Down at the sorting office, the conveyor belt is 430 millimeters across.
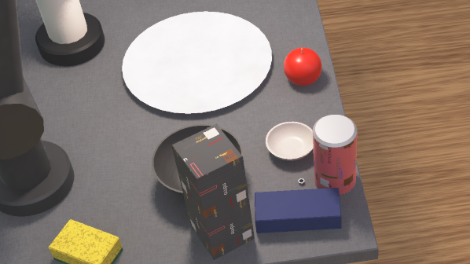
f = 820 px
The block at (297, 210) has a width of 62 millimeters.
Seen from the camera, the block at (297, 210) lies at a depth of 1222 millimeters.
